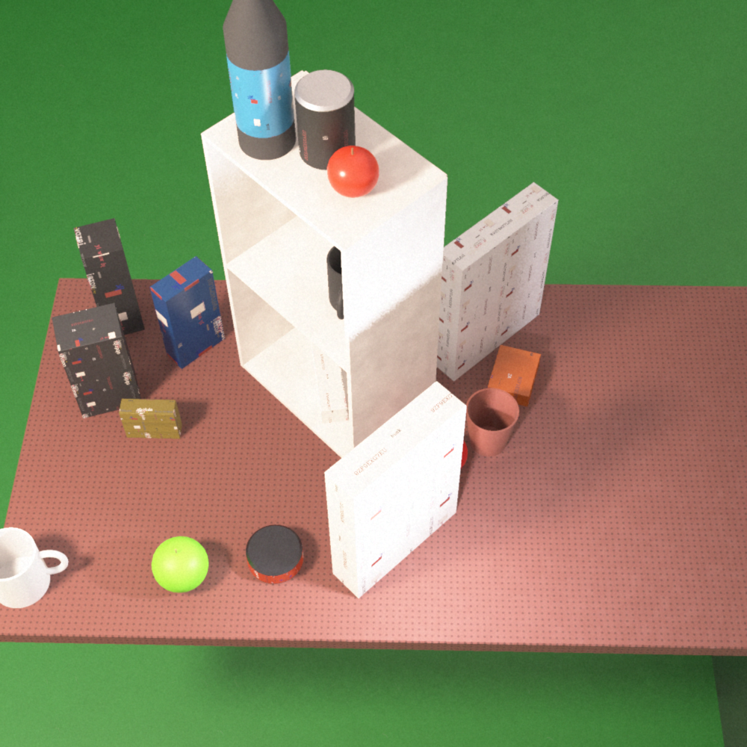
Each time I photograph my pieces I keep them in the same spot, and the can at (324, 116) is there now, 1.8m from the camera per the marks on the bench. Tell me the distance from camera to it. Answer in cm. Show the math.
Depth = 180.0 cm (as stated)
There's nothing to calculate: the depth is 180.0 cm.
